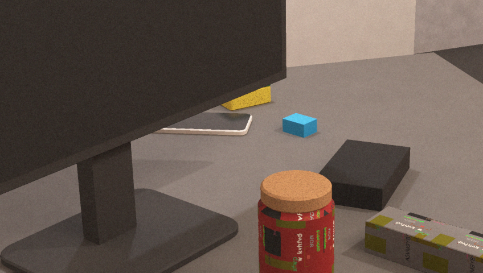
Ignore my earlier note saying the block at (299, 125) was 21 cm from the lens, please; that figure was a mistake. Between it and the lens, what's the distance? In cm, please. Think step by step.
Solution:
Actual size ≈ 4.9 cm
Endpoints: (282, 120), (316, 130)
Size in the image = √((316 - 282)² + (130 - 120)²) = 35 px
Focal length ≈ 980 px
Depth = focal length · actual size / size in the image = 980 · 4.9 / 35 = 137.2 cm
